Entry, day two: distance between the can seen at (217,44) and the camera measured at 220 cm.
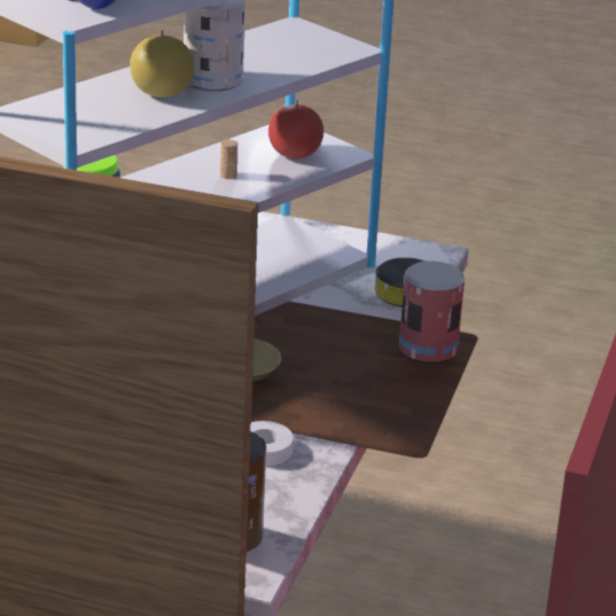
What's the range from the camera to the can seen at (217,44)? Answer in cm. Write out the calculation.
Distance from the camera = 220.0 cm (given)
There's nothing to calculate: the depth is 220.0 cm.
